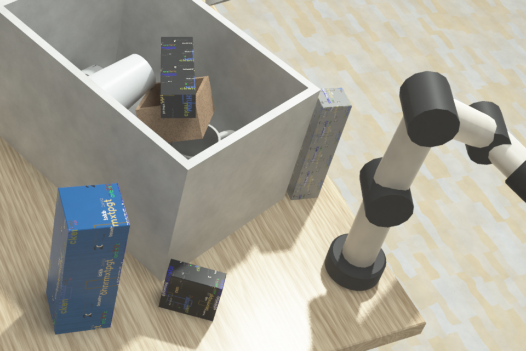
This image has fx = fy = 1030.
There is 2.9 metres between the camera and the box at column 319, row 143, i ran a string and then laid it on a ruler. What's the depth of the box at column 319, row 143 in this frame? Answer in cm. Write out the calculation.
Depth: about 290.0 cm (as stated)
No estimate is needed, so the answer is 290.0 cm.
